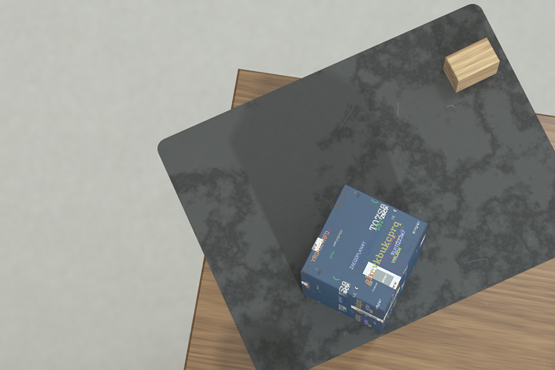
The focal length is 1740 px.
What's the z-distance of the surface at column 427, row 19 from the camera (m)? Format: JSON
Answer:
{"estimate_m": 2.26}
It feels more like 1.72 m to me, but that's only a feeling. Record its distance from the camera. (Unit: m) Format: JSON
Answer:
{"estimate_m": 2.26}
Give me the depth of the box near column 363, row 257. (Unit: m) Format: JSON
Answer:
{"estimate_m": 1.34}
